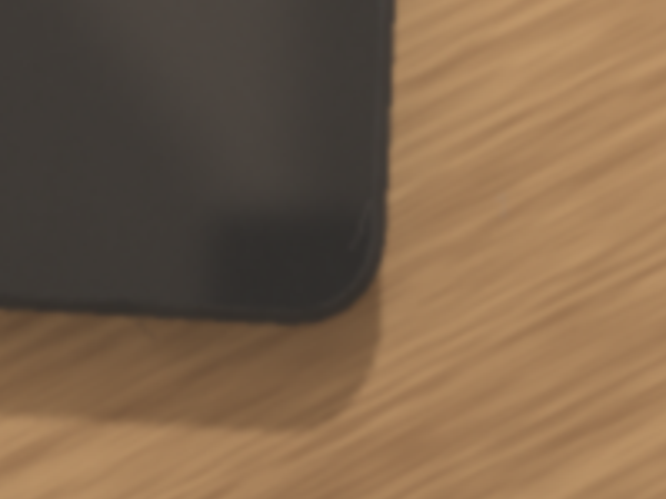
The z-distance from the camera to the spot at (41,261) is 14.4 cm.
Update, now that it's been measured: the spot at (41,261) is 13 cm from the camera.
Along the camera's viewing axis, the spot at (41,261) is 13 cm out.
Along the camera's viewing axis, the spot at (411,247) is 13.9 cm out.
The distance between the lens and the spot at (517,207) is 13.9 cm.
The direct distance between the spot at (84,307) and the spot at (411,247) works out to 3.6 cm.
